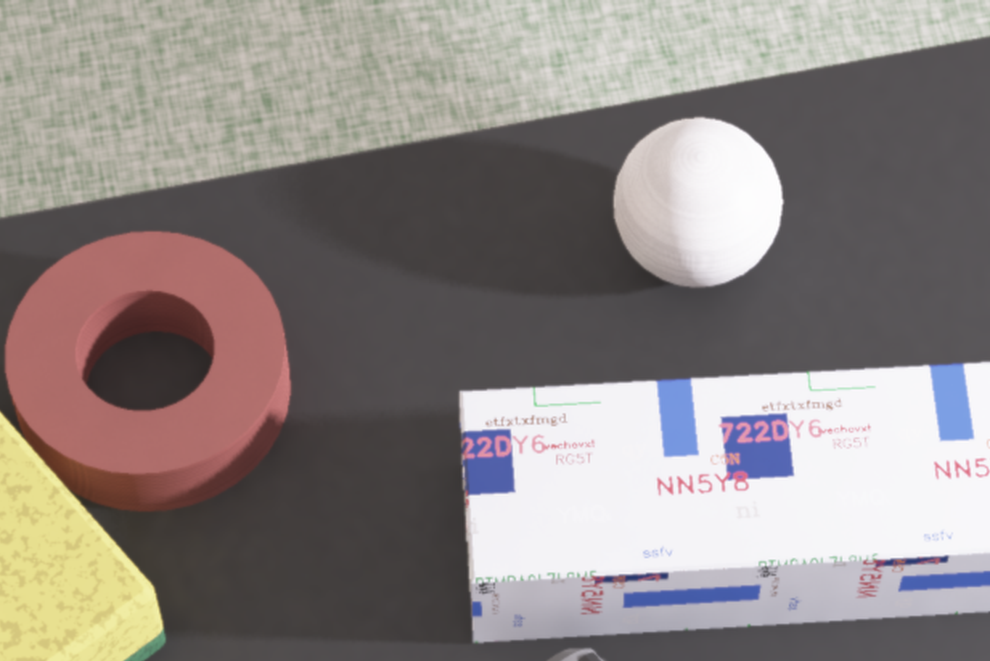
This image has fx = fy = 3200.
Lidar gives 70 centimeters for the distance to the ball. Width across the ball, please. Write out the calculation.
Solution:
Depth ~ 70.0 cm (from the question)
Edge pixels: (614, 203), (780, 203)
Apparent span = 780 - 614 = 166 px
Real span = depth * apparent span / focal length = 70.0 * 166 / 3200 = 3.6 cm
